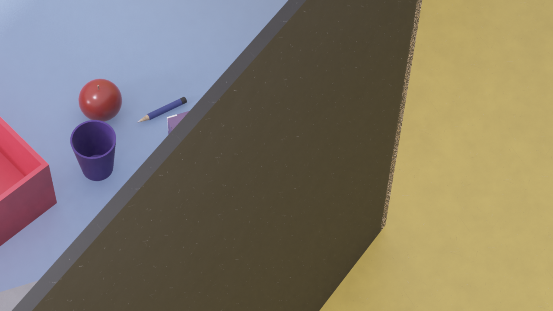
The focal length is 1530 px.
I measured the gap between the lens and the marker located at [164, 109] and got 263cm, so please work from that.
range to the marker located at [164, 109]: 263cm.
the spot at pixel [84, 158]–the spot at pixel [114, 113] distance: 14cm.
